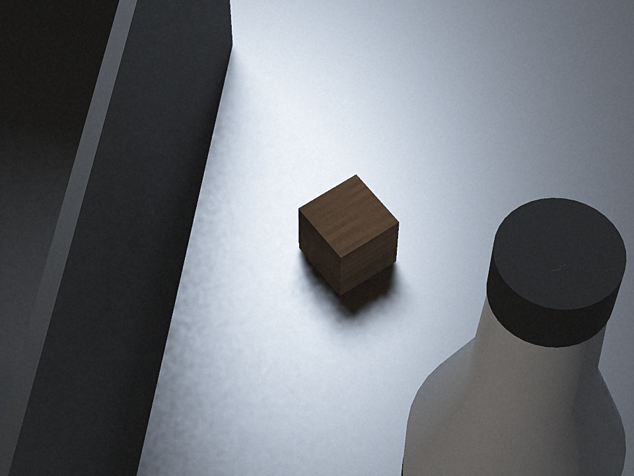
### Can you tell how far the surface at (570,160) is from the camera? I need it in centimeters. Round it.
Around 66 cm.

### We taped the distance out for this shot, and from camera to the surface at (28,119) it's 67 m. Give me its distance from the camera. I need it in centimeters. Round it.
It looks closer to 67 cm, so I'd double-check that 67 m.

